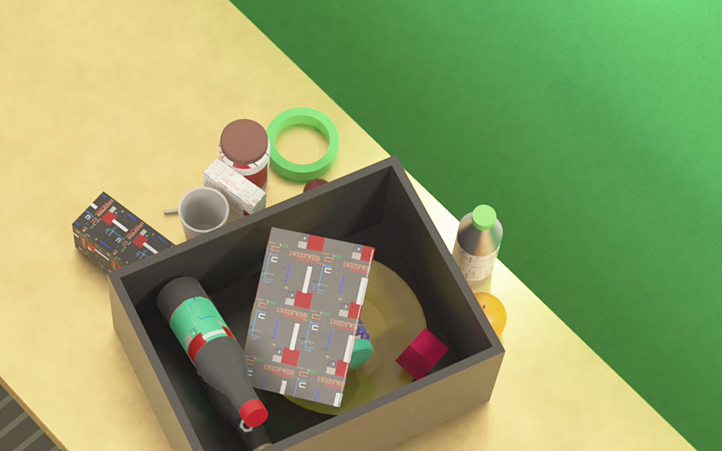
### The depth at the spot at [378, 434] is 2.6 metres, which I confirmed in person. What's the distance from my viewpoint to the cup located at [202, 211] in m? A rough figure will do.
2.8

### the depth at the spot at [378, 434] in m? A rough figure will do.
2.6

